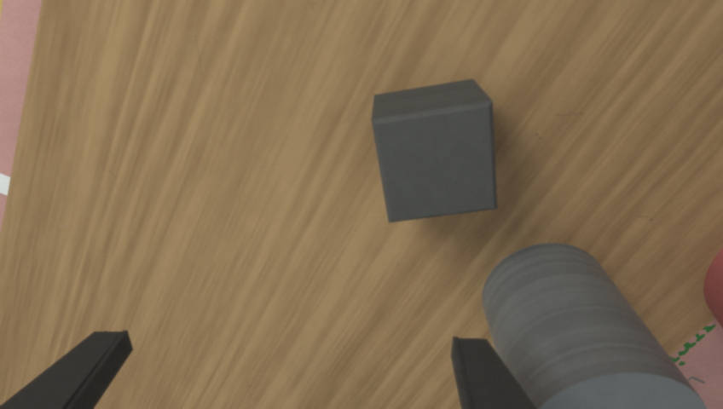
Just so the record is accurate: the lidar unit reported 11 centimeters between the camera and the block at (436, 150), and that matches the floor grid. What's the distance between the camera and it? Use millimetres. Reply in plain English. That's given as 110 millimetres.
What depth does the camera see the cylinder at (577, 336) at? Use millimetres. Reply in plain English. 115 millimetres.
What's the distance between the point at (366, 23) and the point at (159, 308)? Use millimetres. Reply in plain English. 131 millimetres
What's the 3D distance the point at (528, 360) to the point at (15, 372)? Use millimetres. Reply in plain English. Straight line: 212 millimetres.
